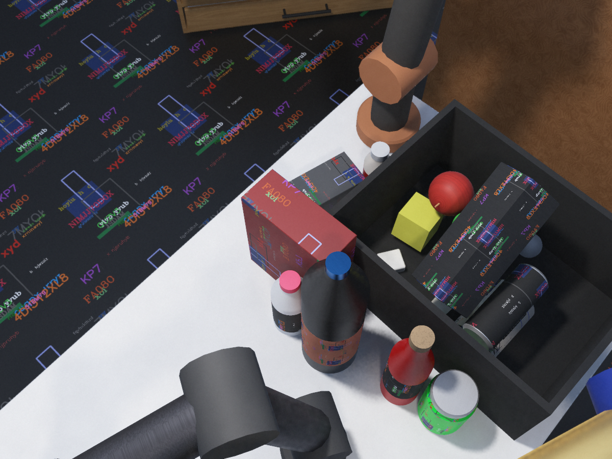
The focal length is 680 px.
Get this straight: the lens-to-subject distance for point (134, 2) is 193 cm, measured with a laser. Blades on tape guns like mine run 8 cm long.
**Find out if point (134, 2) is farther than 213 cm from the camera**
no

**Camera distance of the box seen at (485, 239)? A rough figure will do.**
76 cm

